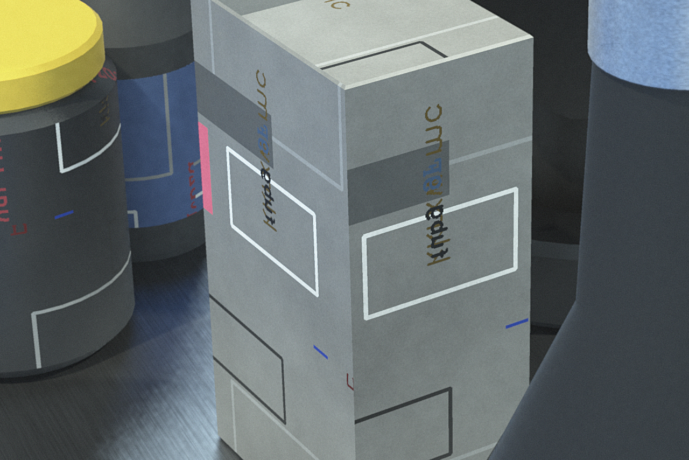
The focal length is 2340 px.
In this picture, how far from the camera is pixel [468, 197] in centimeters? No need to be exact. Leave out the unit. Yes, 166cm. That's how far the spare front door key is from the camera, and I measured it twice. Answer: 68
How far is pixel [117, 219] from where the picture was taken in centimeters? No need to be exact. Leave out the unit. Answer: 83
